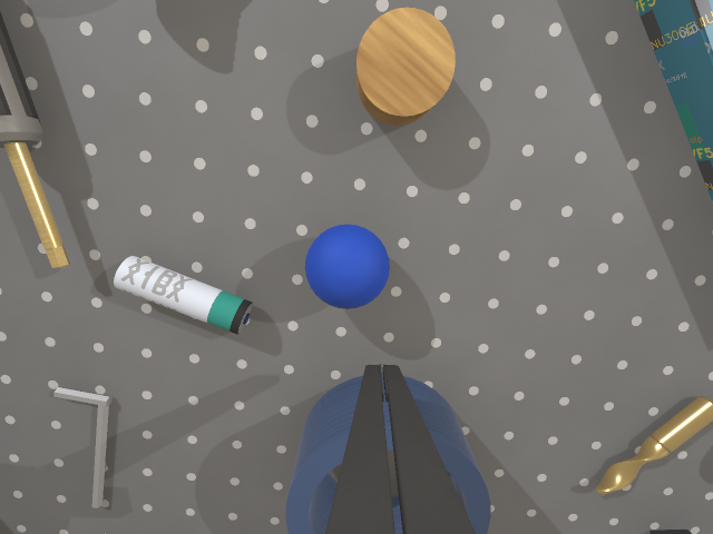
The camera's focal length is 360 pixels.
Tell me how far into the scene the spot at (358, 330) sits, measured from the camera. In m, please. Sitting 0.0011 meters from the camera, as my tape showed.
About 0.203 meters, going by the photo. Is 0.0011 meters a typo?
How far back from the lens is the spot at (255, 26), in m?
0.168 meters.
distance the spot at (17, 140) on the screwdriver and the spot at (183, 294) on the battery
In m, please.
0.099 meters.
